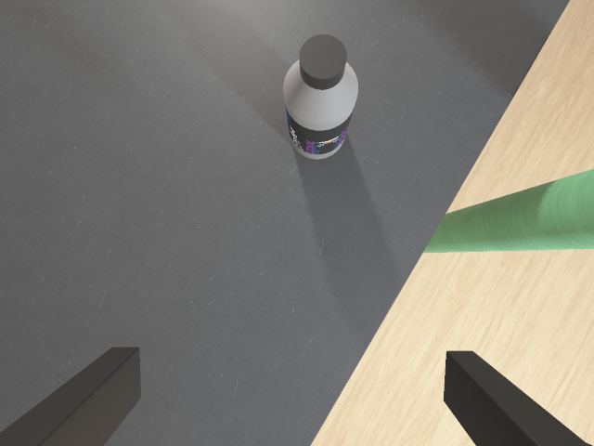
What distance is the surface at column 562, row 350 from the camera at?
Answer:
It's 97.1 centimeters away.
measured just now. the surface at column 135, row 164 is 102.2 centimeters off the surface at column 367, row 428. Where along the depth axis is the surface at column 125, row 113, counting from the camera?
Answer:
32.7 centimeters from the camera.
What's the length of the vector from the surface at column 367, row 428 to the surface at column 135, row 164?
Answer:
You said it's 102.2 centimeters.
